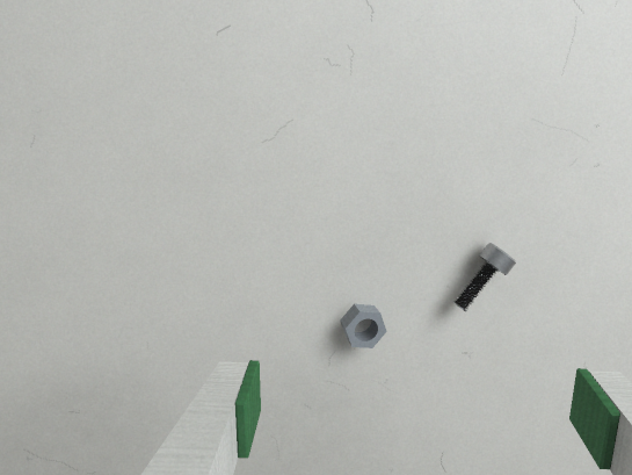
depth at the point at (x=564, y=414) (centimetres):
23
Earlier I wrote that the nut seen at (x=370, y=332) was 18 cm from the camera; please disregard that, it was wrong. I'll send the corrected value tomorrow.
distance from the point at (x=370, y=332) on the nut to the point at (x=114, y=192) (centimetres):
9
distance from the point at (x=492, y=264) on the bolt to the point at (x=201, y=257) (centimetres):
9
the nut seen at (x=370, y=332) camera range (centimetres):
19
